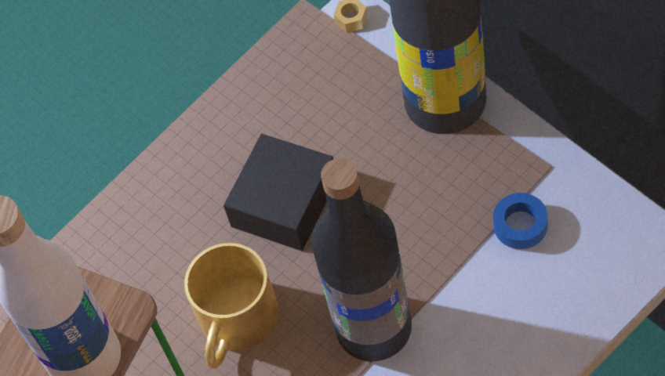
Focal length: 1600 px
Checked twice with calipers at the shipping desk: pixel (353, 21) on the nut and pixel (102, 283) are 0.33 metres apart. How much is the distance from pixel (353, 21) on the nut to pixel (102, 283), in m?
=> 0.33
